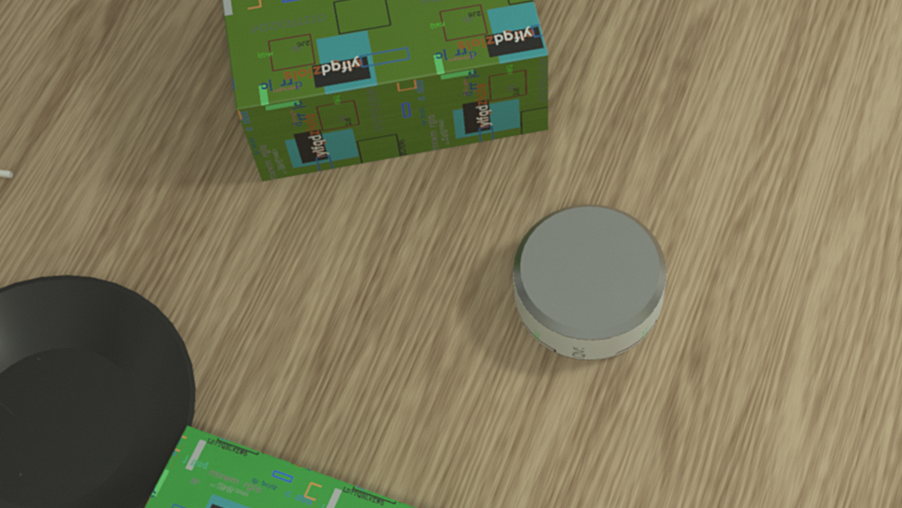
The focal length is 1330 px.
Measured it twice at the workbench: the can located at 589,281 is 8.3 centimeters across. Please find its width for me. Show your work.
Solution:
True size: about 8.3 cm (your figure)
No estimate is needed, so the answer is 8.3 cm.
